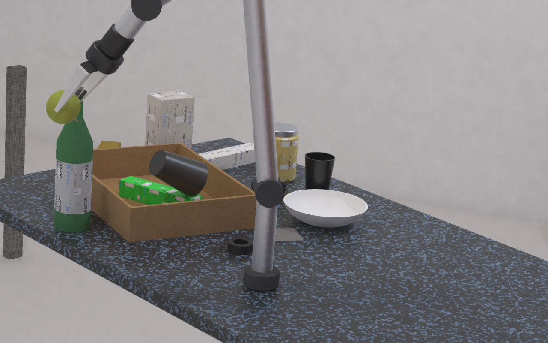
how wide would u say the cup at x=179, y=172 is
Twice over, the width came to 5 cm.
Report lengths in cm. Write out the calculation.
True size = 5.0 cm (as stated)
No estimate is needed, so the answer is 5.0 cm.
